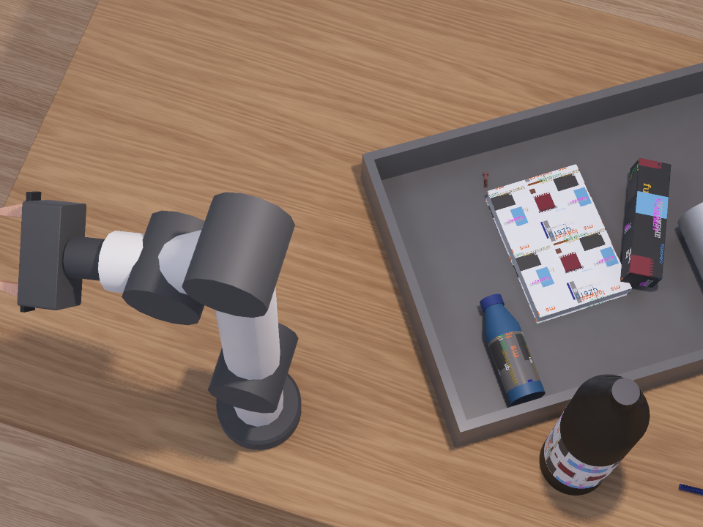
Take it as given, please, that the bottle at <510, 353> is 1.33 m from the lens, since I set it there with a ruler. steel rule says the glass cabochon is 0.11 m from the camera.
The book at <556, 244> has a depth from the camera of 1.39 m.
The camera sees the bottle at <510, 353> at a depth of 1.33 m.
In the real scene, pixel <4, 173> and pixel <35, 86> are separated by 0.15 m, point to point.
